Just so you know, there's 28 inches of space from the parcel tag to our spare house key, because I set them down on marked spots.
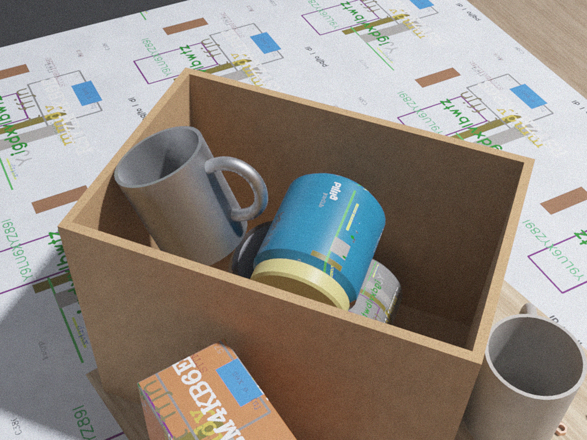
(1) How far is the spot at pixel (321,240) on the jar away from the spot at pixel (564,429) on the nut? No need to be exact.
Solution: 12 inches.
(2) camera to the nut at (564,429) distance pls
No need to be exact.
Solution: 27 inches.
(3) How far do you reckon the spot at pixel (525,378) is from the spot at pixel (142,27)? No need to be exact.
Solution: 28 inches.
